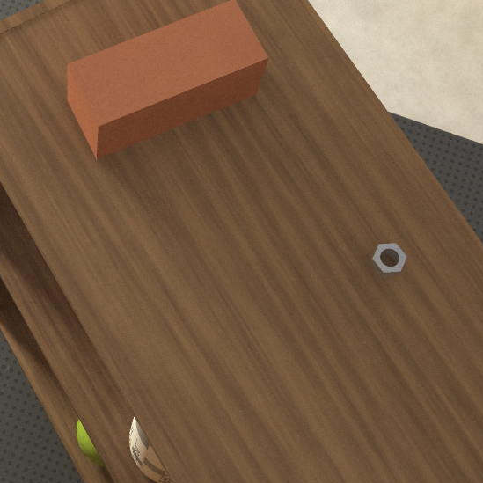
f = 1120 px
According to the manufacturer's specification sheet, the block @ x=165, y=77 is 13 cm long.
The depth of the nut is 73.4 cm.
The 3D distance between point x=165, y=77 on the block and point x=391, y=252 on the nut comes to 18.6 cm.
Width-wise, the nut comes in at 2.2 cm.
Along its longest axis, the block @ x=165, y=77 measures 13 cm.
